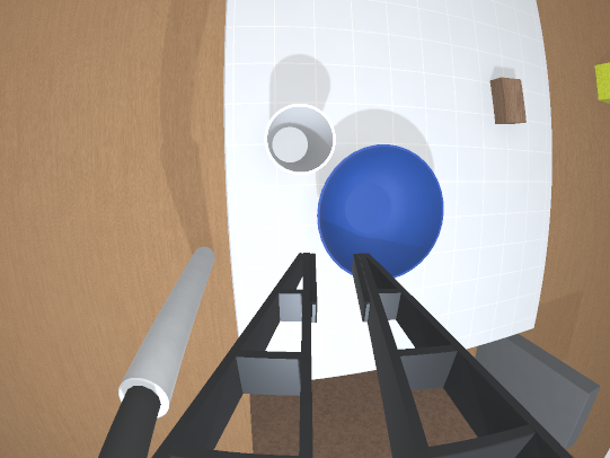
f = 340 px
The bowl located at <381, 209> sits 0.489 m from the camera.
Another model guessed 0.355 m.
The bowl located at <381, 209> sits 0.489 m from the camera.
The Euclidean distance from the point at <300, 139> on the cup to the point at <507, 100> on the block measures 0.356 m.
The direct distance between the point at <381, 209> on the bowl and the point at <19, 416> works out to 2.384 m.
